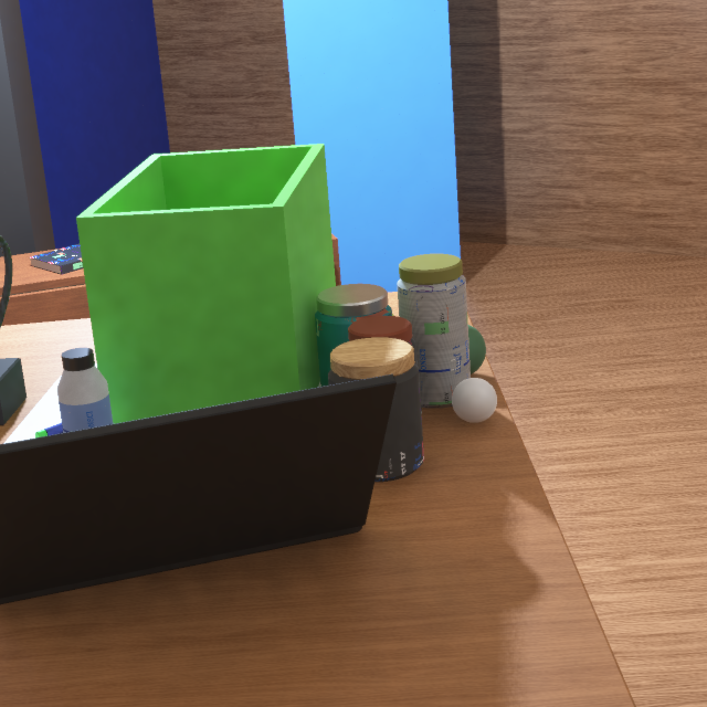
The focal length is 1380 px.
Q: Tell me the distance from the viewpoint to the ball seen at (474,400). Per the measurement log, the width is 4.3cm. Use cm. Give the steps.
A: Actual size = 4.3 cm (from the question)
Opposite edges: (452, 400), (496, 400)
Size in the image = 496 - 452 = 44 px
Depth = focal length * actual size / size in the image = 1380 * 4.3 / 44 = 134.9 cm
